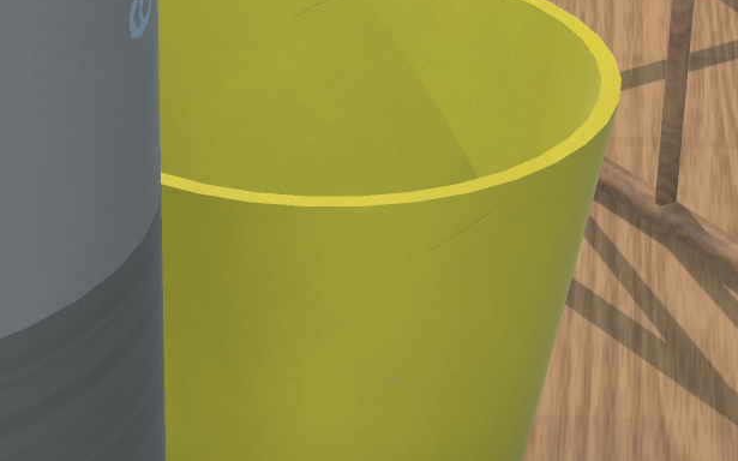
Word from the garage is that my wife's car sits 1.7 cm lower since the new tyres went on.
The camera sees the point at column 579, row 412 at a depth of 47 cm.
